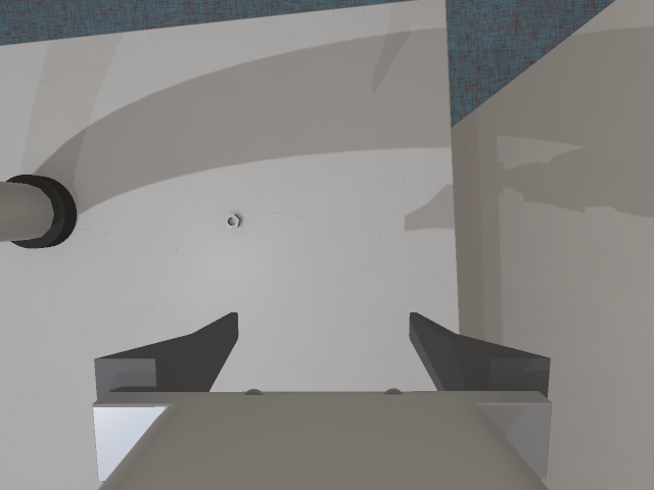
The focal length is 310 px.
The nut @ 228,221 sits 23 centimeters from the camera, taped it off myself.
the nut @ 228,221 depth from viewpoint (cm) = 23
